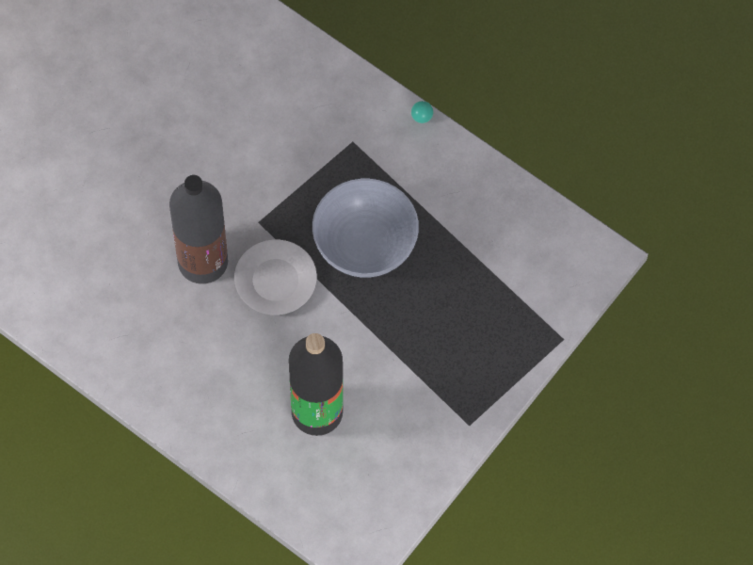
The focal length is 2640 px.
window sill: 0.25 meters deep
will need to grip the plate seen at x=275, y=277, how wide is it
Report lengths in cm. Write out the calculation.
Distance ≈ 457.6 cm
Endpoints: (234, 277), (315, 277)
Apparent span = 315 − 234 = 81 px
Physical span = distance × apparent span / focal length = 457.6 × 81 / 2640 = 14.0 cm
